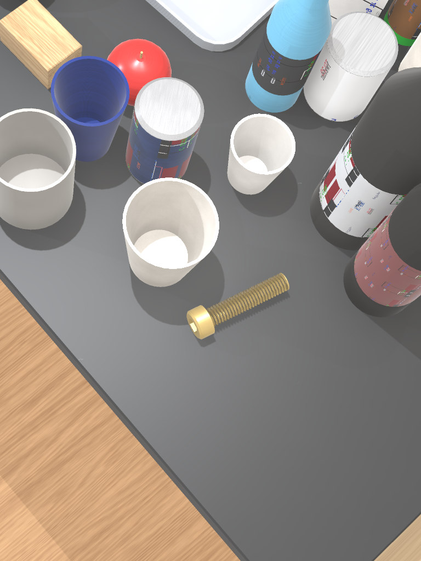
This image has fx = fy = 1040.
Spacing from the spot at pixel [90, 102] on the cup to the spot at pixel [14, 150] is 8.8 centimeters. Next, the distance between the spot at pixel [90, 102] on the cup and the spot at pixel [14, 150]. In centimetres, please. 8.8
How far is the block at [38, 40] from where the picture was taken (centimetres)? 102.1
